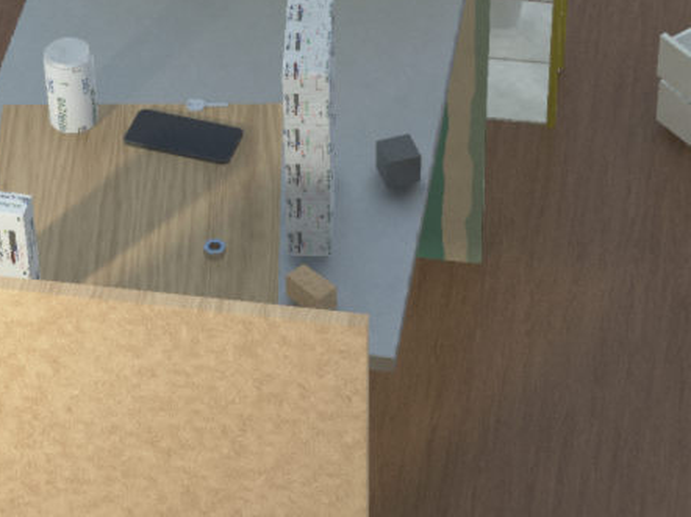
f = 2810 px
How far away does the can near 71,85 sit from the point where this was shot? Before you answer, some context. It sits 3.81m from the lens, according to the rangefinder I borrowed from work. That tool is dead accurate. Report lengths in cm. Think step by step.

Distance: about 381.0 cm, as given
Answer: 381.0 cm
